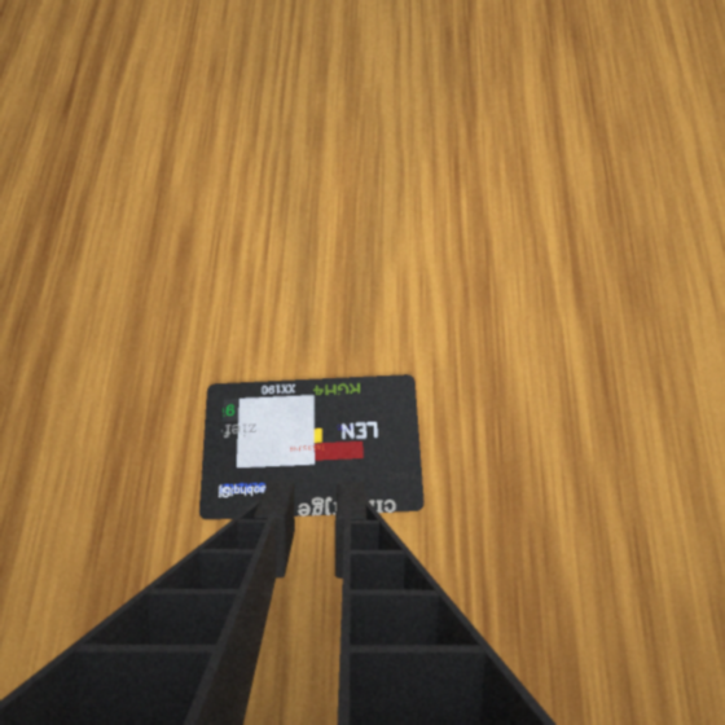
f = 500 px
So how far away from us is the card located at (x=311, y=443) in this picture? 19.7 cm
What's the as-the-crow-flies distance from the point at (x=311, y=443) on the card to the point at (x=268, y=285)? 7.4 cm
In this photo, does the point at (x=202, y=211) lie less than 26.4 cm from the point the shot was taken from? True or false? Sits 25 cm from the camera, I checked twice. true
